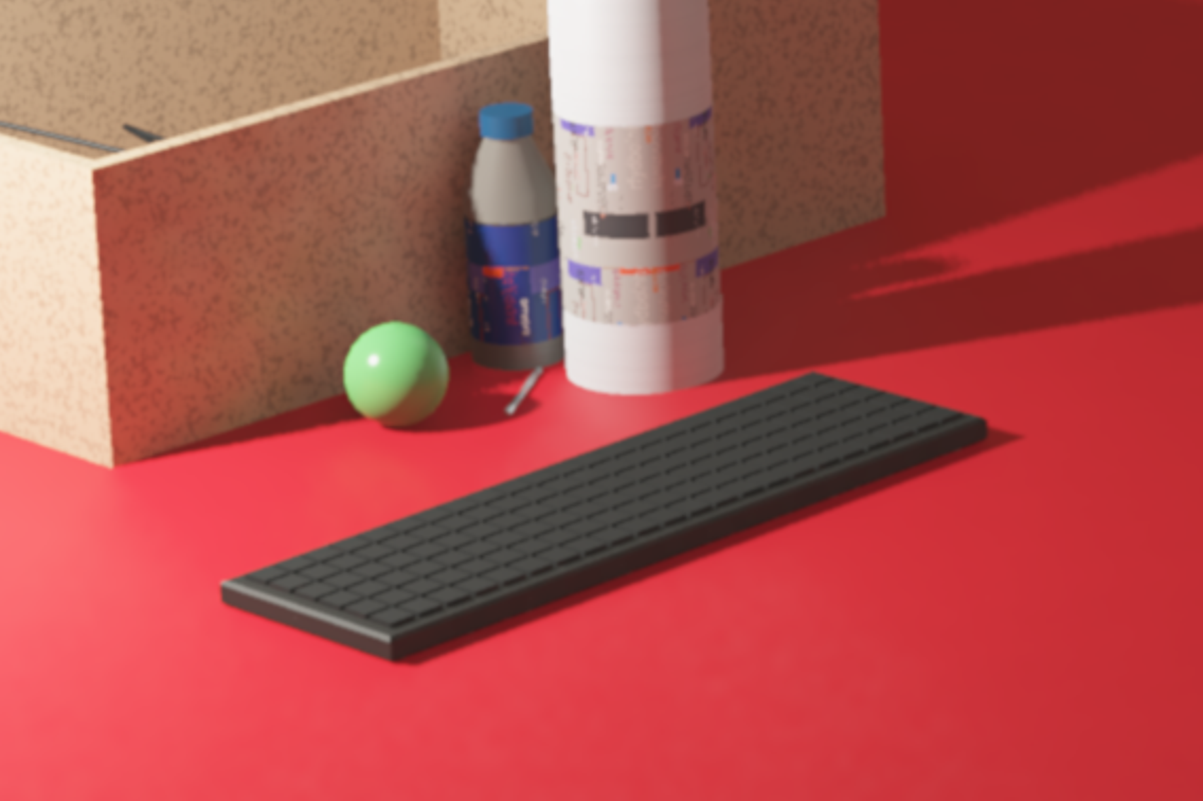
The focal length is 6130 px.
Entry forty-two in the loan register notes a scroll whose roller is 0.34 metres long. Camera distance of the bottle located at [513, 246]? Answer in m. ~3.44 metres
